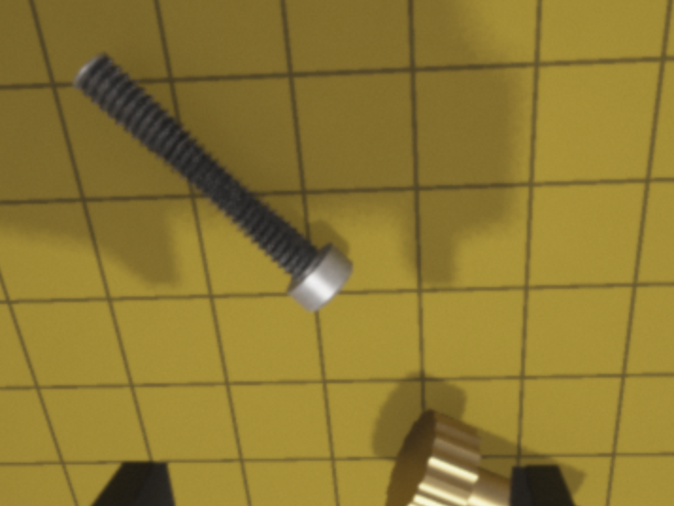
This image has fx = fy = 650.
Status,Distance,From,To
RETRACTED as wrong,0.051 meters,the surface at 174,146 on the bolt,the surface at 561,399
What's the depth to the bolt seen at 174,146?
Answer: Approximately 0.113 meters.
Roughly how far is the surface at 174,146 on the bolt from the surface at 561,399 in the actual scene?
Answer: approx 0.091 meters
